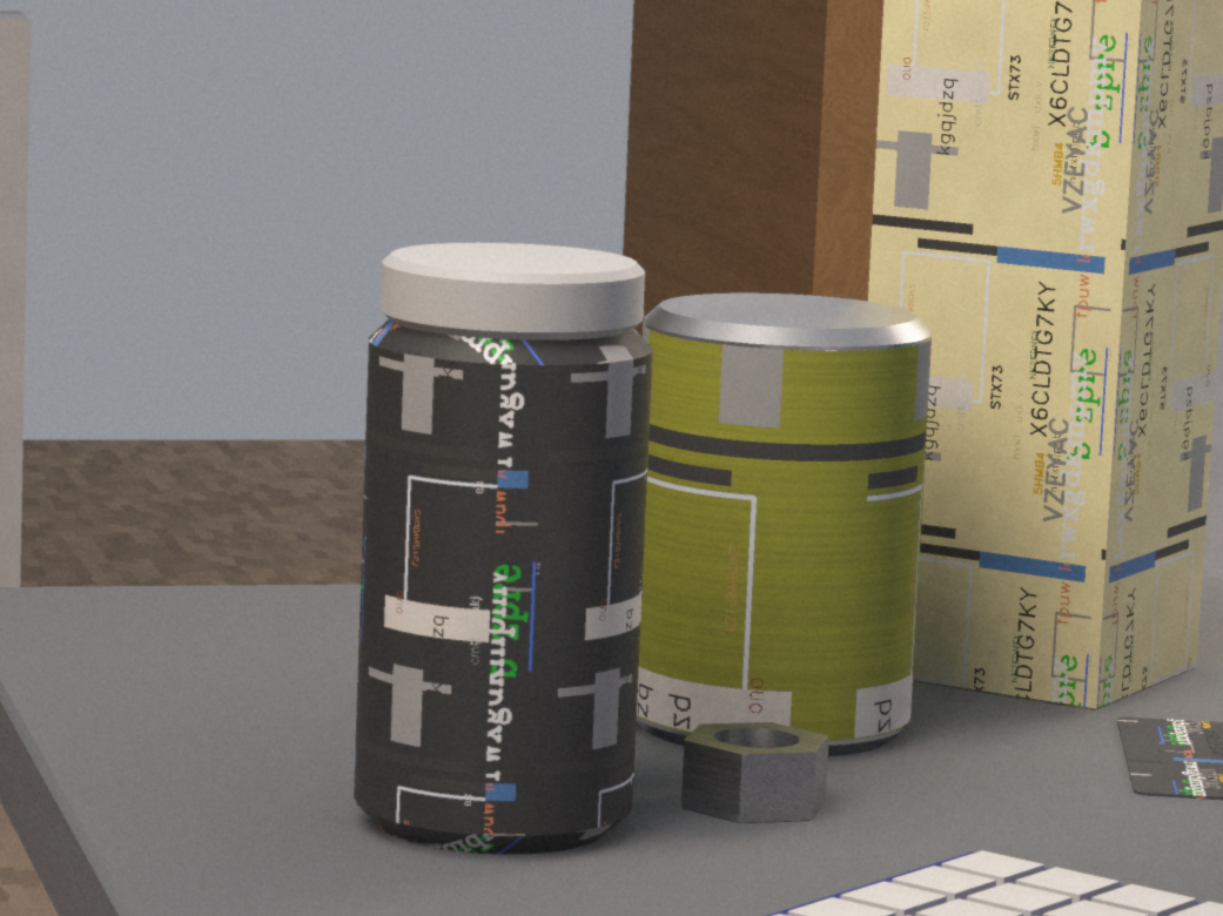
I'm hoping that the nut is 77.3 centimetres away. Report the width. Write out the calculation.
Distance ≈ 107.4 cm
Opposite edges: (682, 769), (825, 775)
Apparent size = sqrt((825 - 682)^2 + (775 - 769)^2) = 143 px
Focal length ≈ 4480 px
Real size = distance * apparent size / focal length = 107.4 * 143 / 4480 = 3.4 cm
